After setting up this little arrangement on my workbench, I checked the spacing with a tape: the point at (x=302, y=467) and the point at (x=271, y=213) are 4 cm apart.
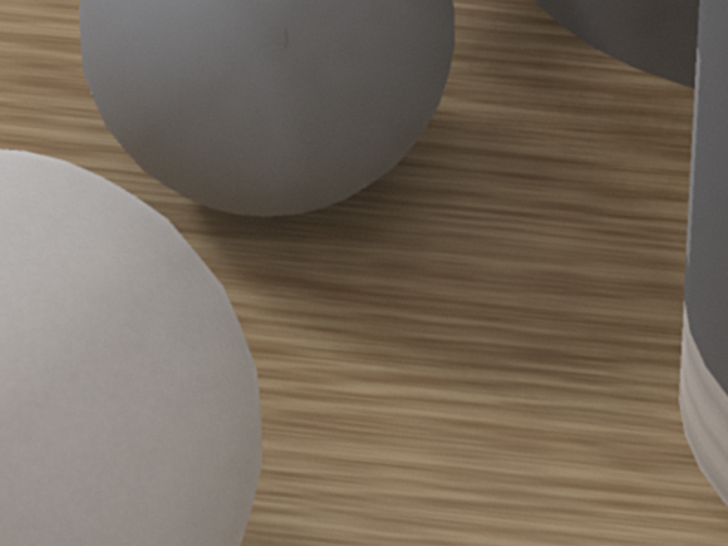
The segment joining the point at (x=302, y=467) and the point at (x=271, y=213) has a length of 4 cm.
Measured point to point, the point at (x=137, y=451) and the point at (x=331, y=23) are 9 cm apart.
